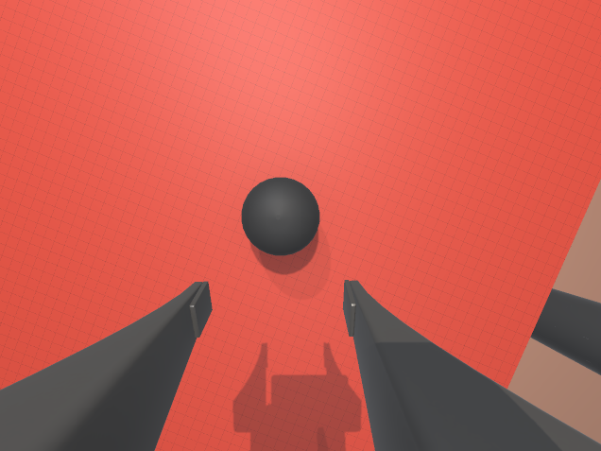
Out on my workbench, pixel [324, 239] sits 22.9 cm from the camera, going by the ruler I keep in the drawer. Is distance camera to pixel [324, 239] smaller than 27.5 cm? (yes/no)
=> Yes
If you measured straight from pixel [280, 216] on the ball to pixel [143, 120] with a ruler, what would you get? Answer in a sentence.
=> The segment joining pixel [280, 216] on the ball and pixel [143, 120] has a length of 14.6 cm.
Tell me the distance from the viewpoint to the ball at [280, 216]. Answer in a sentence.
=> Relative to the camera, the ball at [280, 216] sits at a depth of 17.2 cm.
